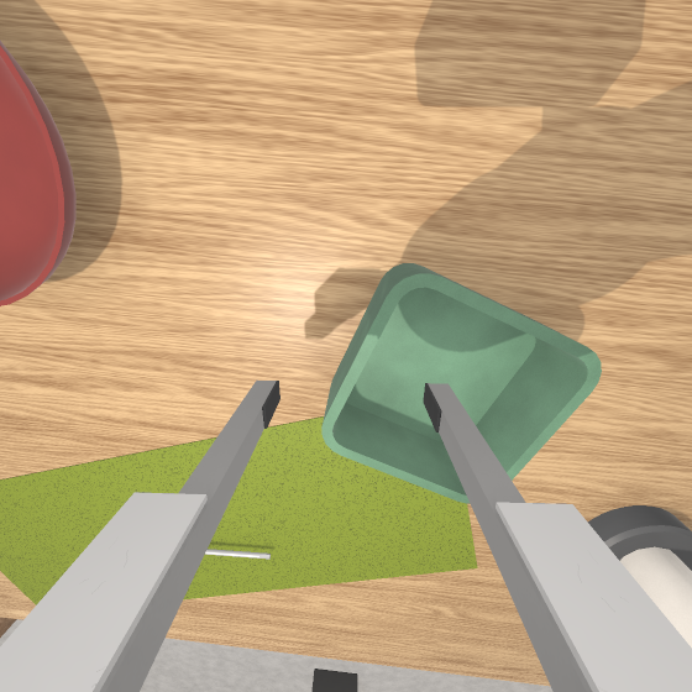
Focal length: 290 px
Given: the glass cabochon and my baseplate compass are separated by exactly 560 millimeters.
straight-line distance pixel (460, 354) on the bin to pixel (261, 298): 143 millimeters
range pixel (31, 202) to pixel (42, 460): 229 millimeters
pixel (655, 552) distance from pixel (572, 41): 354 millimeters
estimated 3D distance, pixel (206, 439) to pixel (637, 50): 359 millimeters
